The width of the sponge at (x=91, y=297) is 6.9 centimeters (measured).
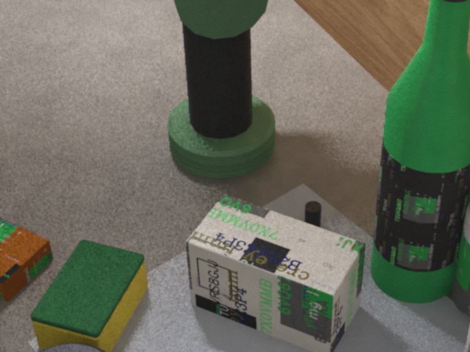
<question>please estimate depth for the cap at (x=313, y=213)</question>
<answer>Around 89.3 centimeters.</answer>
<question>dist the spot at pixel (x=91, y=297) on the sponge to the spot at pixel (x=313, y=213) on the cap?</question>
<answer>Around 21.7 centimeters.</answer>
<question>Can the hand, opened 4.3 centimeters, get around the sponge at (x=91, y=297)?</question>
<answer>No.</answer>
